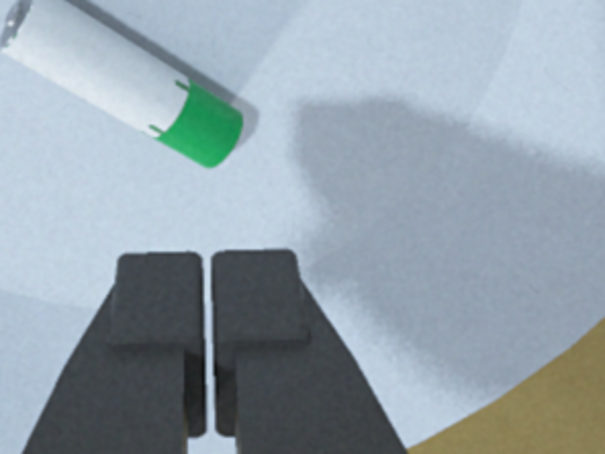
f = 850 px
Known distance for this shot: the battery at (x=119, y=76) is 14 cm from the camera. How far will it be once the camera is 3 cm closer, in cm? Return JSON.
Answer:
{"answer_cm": 11}
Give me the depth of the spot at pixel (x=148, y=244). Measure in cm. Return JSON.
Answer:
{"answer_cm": 17.6}
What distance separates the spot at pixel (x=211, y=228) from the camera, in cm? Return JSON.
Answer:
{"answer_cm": 17.8}
